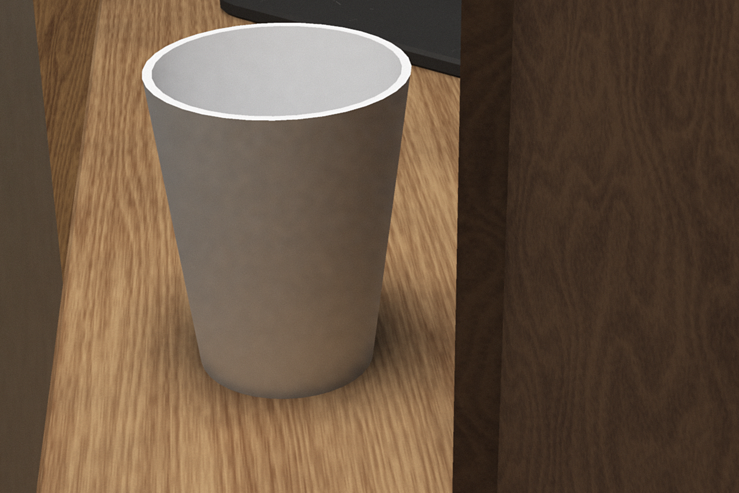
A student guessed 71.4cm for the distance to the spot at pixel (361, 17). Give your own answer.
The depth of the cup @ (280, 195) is 51.4cm.
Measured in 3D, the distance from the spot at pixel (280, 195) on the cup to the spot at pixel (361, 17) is 38.1cm.
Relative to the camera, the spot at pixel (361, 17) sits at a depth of 87.9cm.
